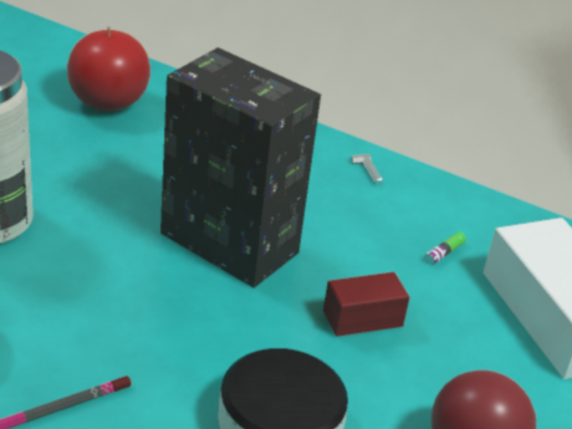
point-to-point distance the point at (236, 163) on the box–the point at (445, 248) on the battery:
20.6 cm
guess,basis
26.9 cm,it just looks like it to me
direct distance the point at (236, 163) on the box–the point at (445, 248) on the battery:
20.6 cm
